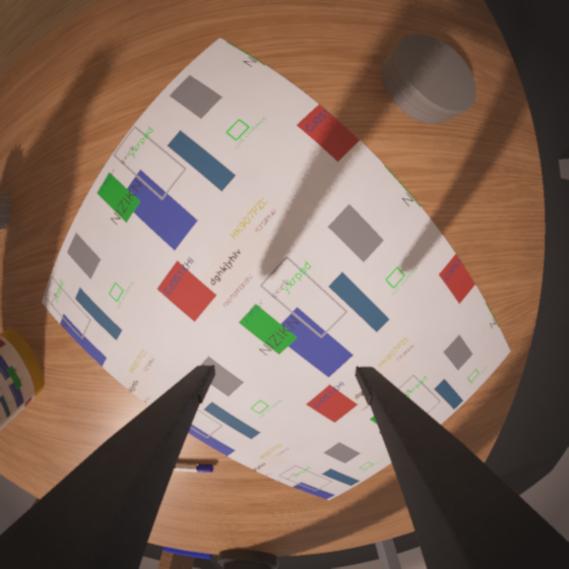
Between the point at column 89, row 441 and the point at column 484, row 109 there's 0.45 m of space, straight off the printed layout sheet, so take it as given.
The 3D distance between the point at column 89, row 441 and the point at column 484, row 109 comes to 0.45 m.
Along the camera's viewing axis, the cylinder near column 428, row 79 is 0.09 m out.
